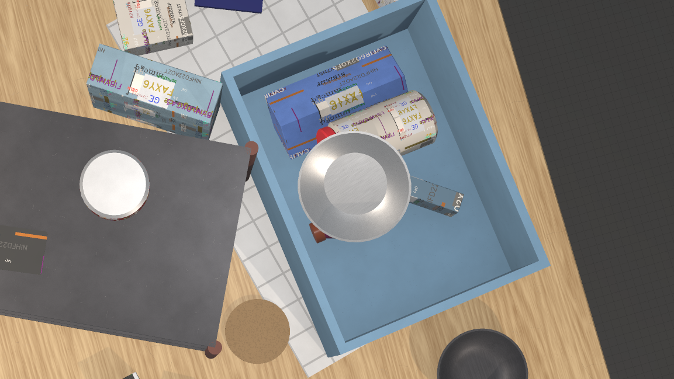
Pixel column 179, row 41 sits 2.7 m from the camera.
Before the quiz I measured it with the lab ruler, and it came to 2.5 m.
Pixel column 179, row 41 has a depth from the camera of 2.5 m.
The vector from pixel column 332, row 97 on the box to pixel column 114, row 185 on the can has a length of 0.4 m.
